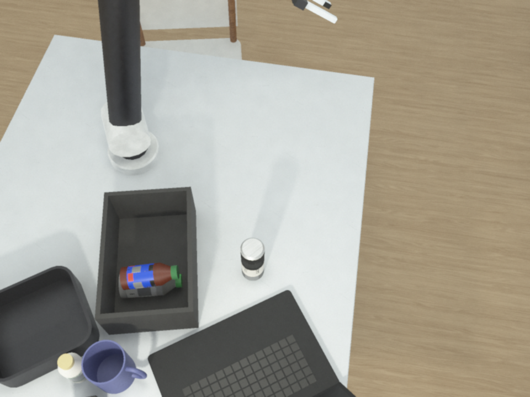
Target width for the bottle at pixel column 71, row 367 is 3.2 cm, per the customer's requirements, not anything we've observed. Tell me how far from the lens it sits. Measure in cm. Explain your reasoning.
Real size ≈ 4.1 cm
Endpoints: (59, 371), (80, 366)
Apparent size = √((80 - 59)² + (371 - 366)²) = 22 px
Focal length ≈ 530 px
Depth = focal length × real size / apparent size = 530 × 4.1 / 22 = 98.8 cm
